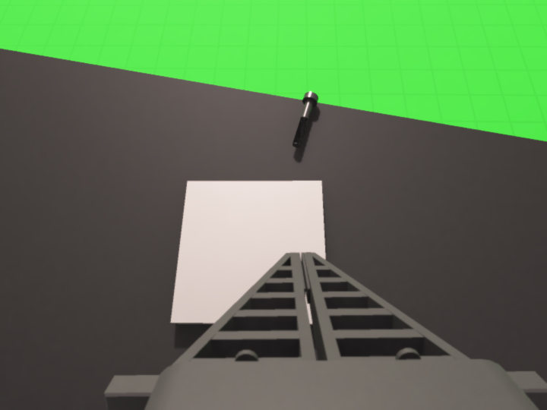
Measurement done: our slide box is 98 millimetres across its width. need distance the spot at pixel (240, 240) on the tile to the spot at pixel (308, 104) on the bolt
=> 113 millimetres
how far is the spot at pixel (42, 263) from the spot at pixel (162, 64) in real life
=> 174 millimetres
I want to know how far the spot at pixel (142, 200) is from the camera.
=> 231 millimetres
